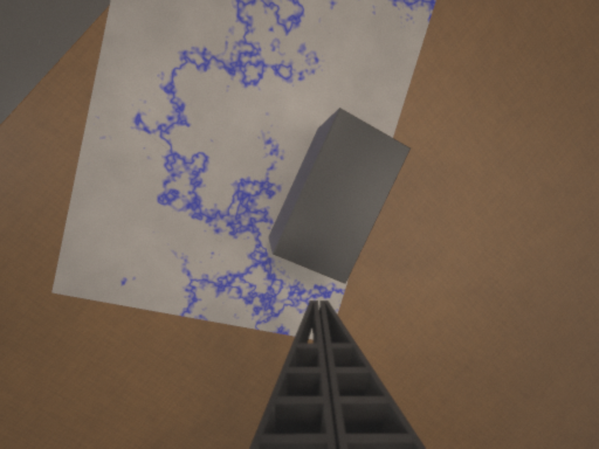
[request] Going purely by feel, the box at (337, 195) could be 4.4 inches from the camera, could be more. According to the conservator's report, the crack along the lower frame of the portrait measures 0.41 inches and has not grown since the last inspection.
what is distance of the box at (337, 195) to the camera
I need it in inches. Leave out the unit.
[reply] 5.8
